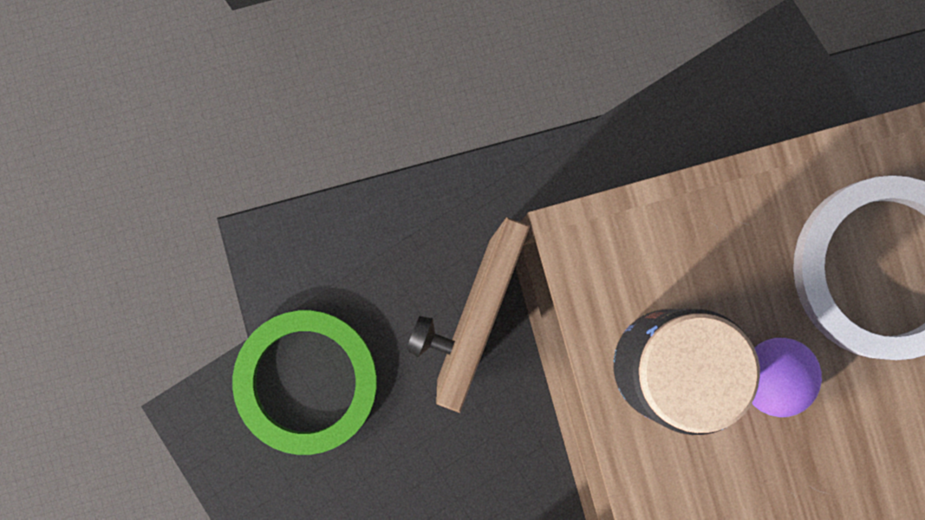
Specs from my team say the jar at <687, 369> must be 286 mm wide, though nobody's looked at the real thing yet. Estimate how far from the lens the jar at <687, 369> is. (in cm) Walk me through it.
Physical span ≈ 6.0 cm
Edges: (686, 308), (686, 433)
Apparent span = 433 − 308 = 125 px
Focal length ≈ 1820 px
Depth = focal length × physical span ÷ apparent span = 1820 × 6.0 ÷ 125 = 87.4 cm
